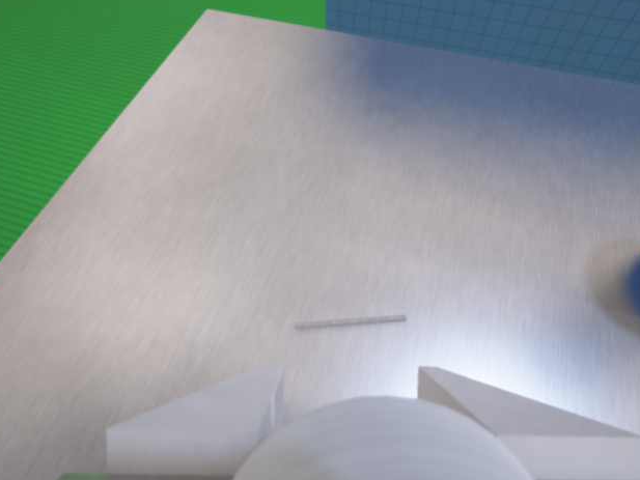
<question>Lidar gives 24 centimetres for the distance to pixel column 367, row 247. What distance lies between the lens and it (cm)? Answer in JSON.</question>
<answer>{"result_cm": 24}</answer>
